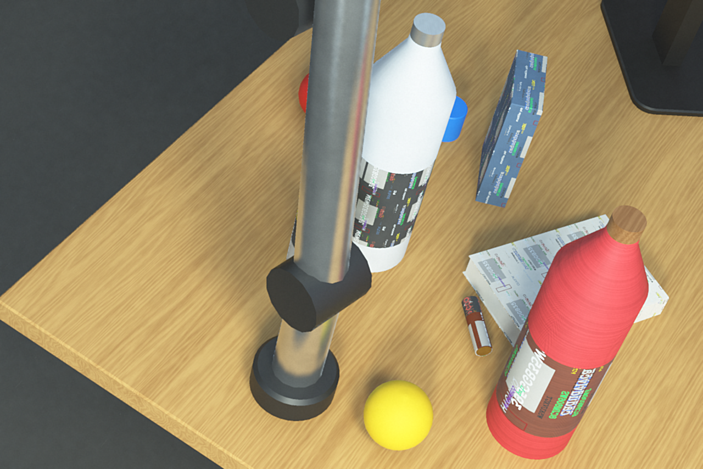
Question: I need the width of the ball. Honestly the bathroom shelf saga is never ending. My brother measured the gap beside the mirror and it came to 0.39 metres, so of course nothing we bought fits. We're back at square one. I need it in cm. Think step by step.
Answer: Depth: about 133.9 cm
Edges: (363, 415), (433, 415)
Apparent span = 433 - 363 = 70 px
Focal length: about 1420 px
Physical span = depth * apparent span / focal length = 133.9 * 70 / 1420 = 6.6 cm
